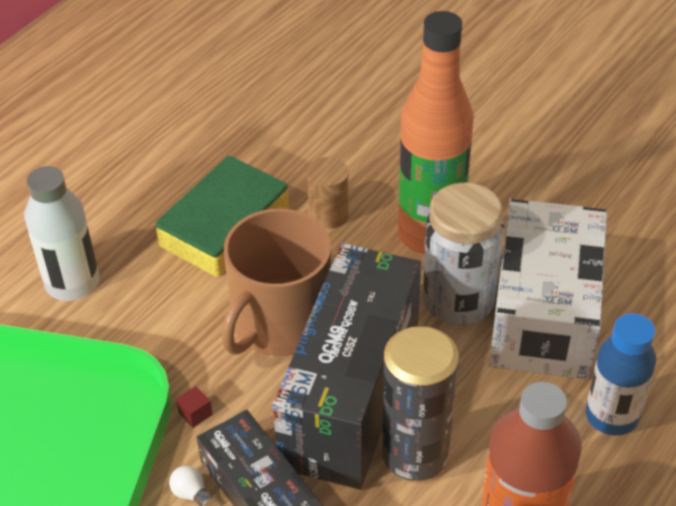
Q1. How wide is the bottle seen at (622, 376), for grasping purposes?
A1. 4.3 cm

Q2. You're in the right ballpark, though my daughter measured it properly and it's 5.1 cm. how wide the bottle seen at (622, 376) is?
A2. 5.1 cm

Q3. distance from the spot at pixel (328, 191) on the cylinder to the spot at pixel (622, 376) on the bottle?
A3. 38.4 cm

